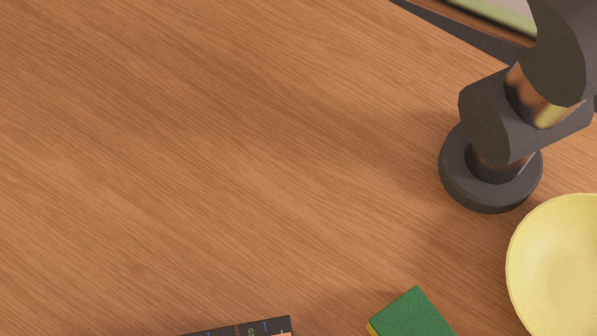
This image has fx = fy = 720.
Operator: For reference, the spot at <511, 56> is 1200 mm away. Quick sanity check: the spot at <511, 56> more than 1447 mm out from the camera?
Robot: No
